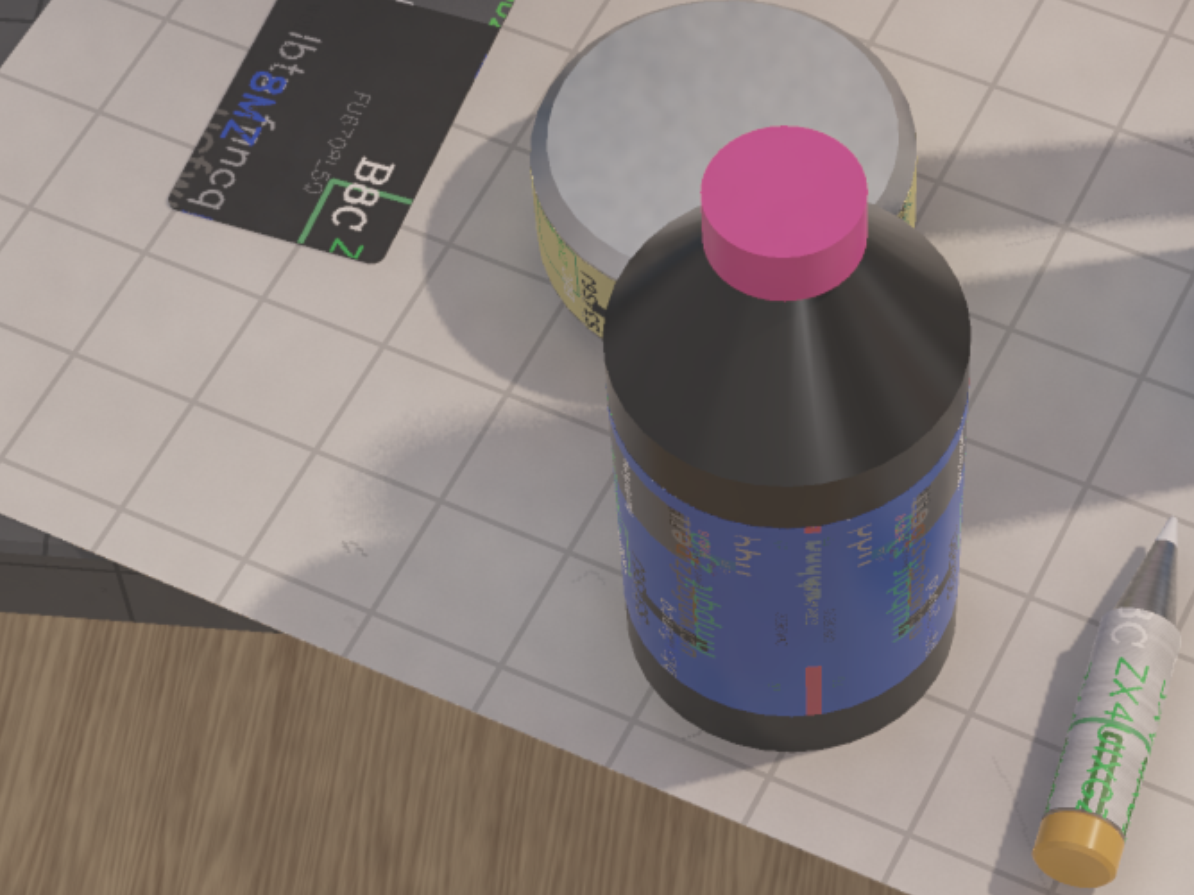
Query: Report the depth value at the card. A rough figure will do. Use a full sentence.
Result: Measured from the camera, the card is 34 in away.
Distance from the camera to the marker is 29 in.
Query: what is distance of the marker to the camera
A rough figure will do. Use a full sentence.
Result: The z-distance from the camera to the marker is 29 in.
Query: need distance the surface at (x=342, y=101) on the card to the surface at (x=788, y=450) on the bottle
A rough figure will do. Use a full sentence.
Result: The 3D distance between the surface at (x=342, y=101) on the card and the surface at (x=788, y=450) on the bottle comes to 9 in.
